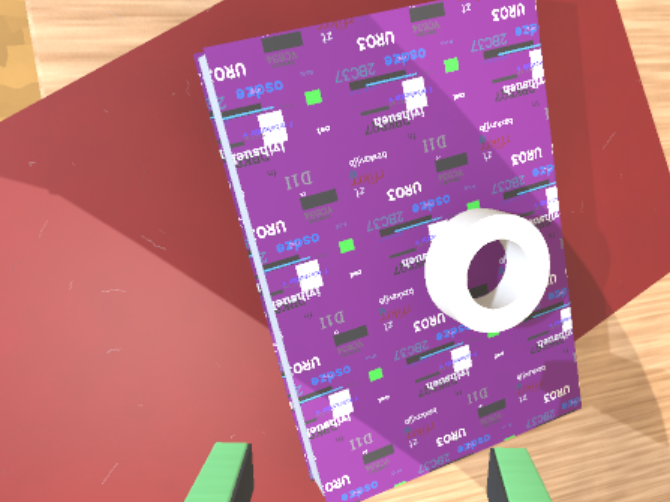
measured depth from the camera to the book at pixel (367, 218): 29.3 centimeters.
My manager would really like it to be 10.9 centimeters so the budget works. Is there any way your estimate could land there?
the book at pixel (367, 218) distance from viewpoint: 29.3 centimeters.
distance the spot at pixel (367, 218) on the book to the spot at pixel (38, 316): 14.6 centimeters.
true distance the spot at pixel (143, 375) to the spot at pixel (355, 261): 11 centimeters.
